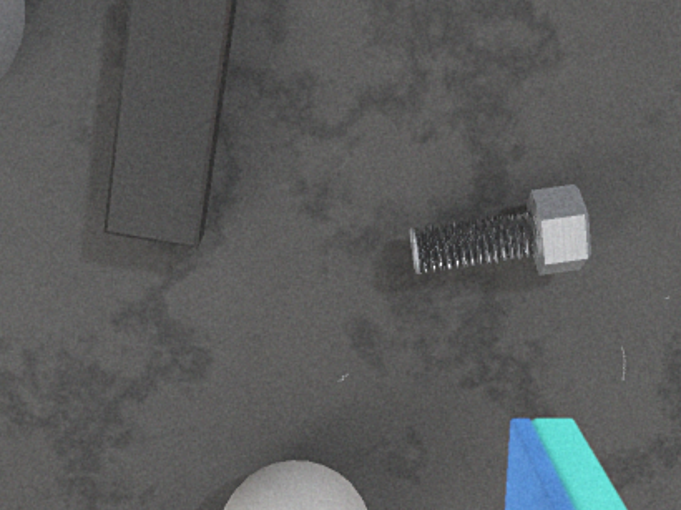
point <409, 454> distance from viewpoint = 27.2 cm
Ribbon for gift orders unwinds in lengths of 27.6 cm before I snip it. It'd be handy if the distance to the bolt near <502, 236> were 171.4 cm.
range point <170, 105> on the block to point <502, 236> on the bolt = 8.4 cm
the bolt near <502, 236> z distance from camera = 24.2 cm
